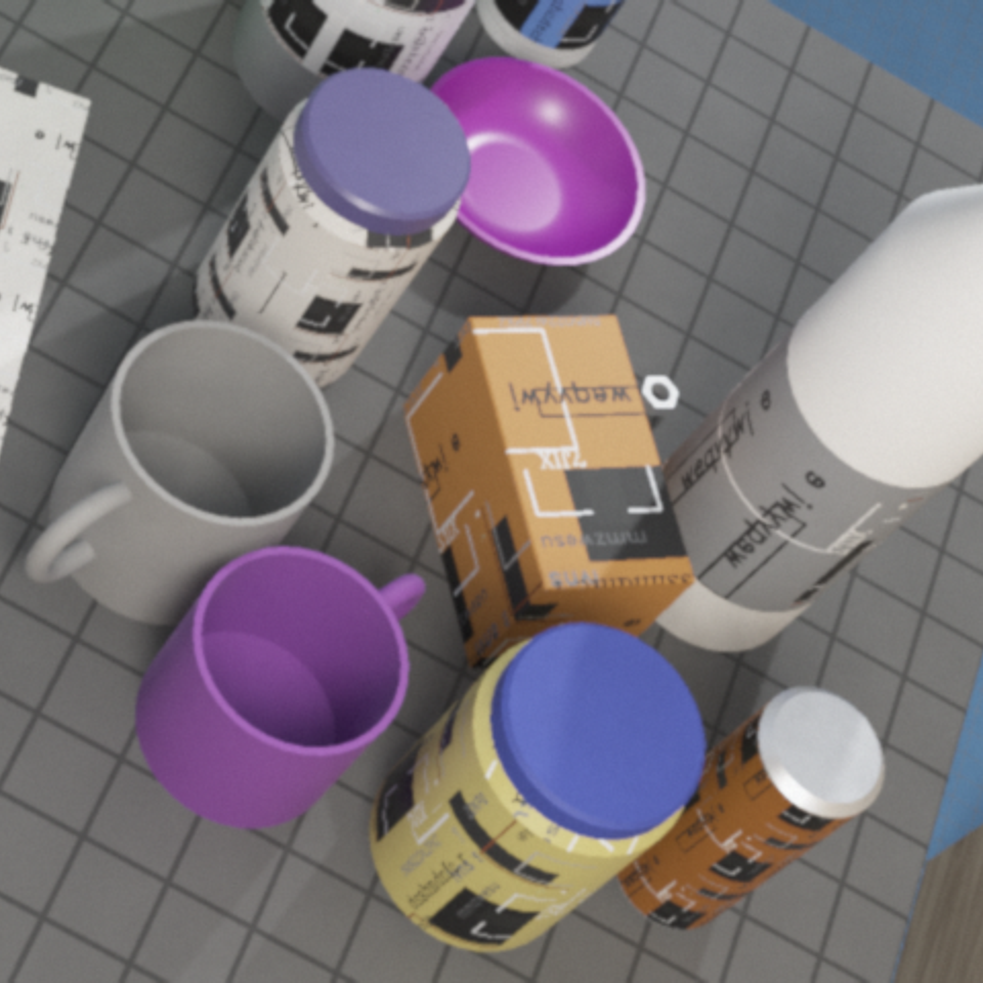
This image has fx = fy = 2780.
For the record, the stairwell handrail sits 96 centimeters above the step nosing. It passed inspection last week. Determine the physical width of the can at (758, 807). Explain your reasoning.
Depth ≈ 106.8 cm
Opposite edges: (707, 756), (788, 864)
Apparent size = √((788 − 707)² + (864 − 756)²) = 135 px
Actual size = depth × apparent size ÷ focal length = 106.8 × 135 ÷ 2780 = 5.2 cm
